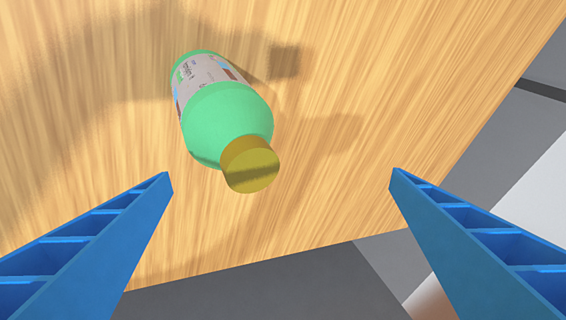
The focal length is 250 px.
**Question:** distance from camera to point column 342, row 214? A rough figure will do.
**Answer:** 48 cm

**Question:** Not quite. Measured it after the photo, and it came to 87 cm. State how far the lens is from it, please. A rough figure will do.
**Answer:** 87 cm

